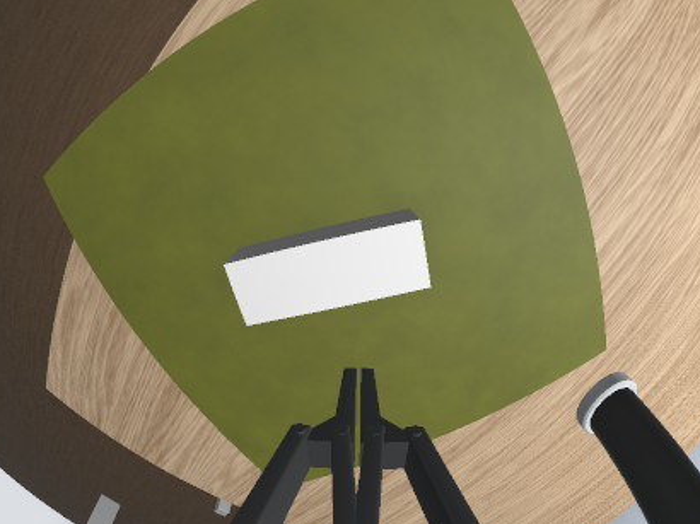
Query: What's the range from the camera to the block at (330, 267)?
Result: 23 centimeters
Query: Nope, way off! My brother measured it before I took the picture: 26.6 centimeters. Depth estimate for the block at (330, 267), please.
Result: 26.6 centimeters
